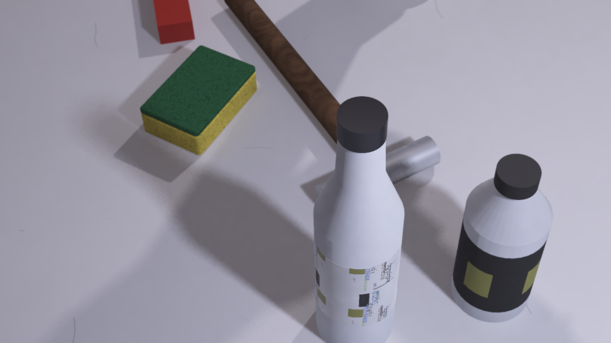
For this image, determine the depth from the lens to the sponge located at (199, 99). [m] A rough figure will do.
Approx. 0.82 m.
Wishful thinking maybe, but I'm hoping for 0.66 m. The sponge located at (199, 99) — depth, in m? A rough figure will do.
Approx. 0.82 m.
